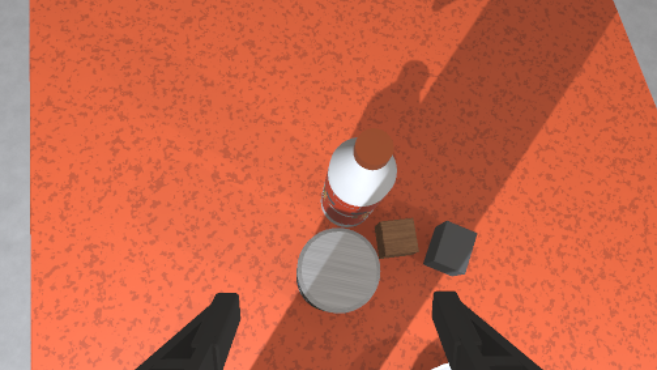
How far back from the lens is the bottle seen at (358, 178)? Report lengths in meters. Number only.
0.356
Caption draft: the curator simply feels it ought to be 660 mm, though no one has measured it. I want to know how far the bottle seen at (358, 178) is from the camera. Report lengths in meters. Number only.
0.356
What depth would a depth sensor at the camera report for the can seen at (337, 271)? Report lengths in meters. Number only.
0.378
